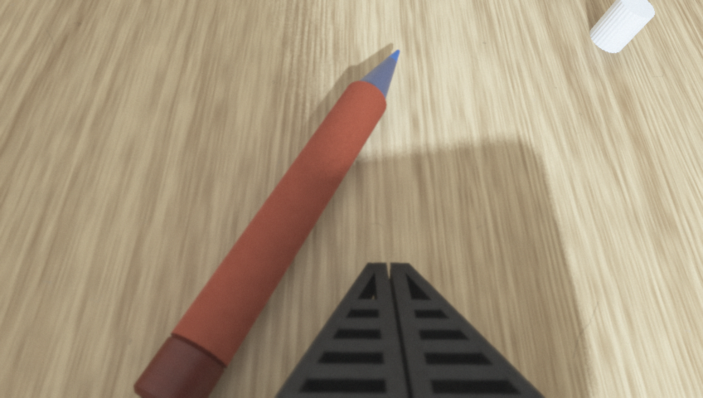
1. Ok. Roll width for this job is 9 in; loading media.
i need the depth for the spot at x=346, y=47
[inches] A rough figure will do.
7
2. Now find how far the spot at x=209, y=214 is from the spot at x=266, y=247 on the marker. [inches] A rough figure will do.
1
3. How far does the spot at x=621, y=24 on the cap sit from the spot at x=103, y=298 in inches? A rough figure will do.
8
